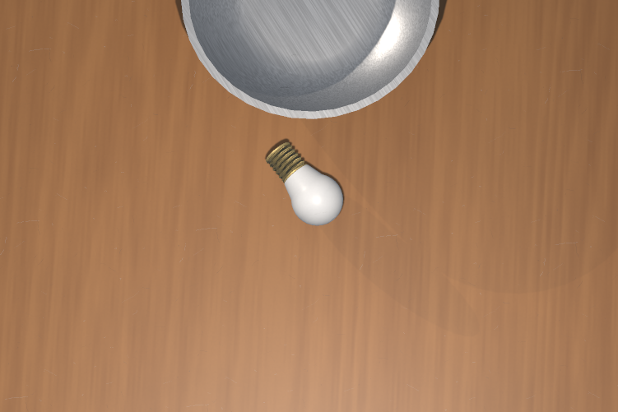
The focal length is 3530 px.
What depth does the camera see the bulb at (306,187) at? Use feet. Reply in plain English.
About 4.4 ft from the camera.

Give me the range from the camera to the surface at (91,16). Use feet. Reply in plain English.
It's roughly 4.6 ft from the lens.

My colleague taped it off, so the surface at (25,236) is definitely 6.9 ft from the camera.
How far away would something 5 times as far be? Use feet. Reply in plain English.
That comes to 34.5 ft.

